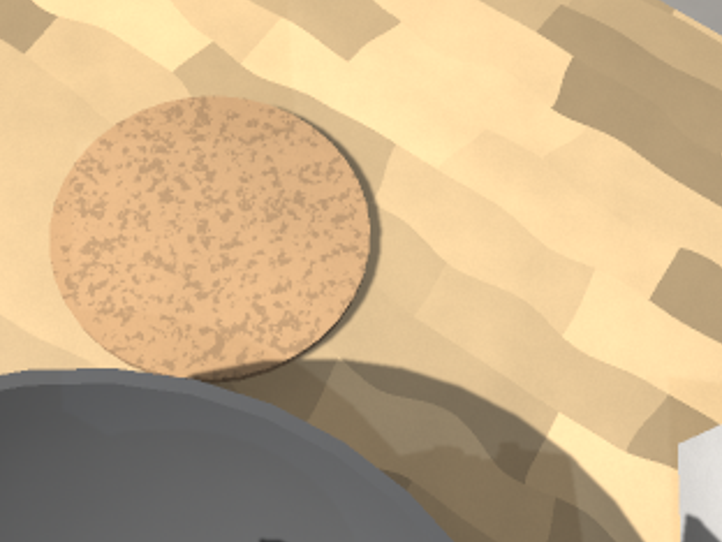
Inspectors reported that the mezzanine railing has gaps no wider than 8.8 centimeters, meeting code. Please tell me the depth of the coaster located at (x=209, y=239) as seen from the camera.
Maybe 22.6 centimeters.
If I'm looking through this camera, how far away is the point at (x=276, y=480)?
17.2 centimeters, roughly.
